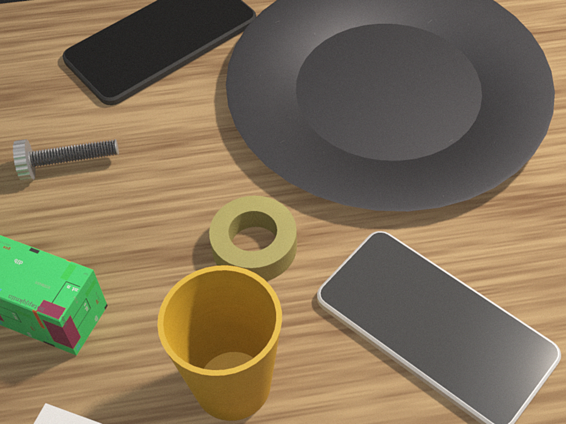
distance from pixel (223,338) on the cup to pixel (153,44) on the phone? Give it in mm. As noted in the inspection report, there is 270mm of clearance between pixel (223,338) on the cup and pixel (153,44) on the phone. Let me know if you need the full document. Using the given value, 270mm.
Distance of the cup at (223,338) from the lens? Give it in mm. 534mm.
